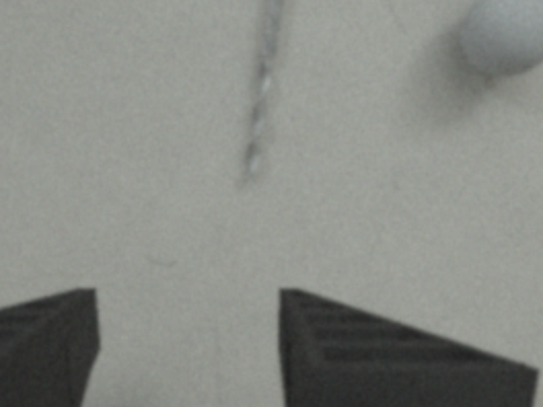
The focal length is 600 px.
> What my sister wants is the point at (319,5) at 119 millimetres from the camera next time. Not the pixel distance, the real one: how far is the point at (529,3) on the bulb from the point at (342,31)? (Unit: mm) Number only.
42
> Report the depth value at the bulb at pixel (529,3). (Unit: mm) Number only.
132
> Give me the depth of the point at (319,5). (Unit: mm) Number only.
148
